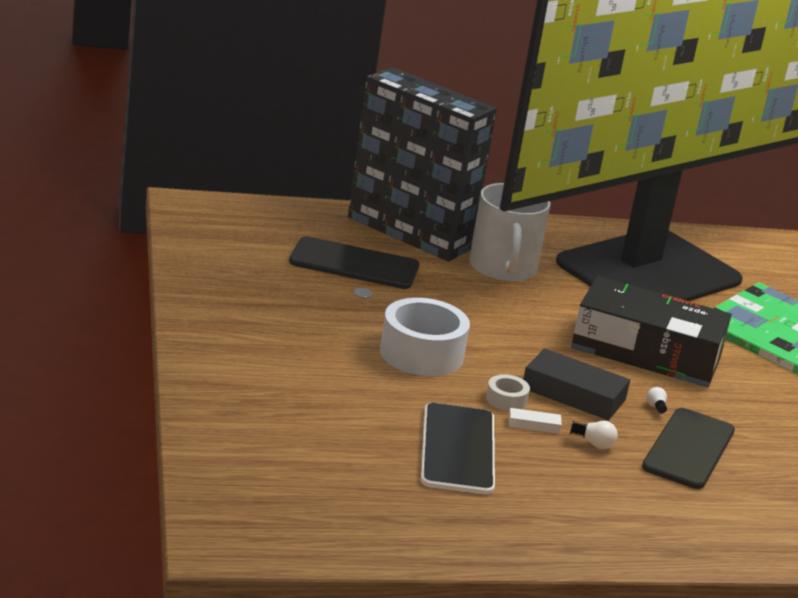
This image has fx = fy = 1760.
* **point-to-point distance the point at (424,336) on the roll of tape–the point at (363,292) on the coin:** 19 centimetres.
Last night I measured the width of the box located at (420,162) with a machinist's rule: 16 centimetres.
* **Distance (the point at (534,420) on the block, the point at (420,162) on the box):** 42 centimetres.
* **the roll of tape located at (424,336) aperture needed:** 9 centimetres.
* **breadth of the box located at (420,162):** 16 centimetres.
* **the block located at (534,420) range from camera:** 178 centimetres.
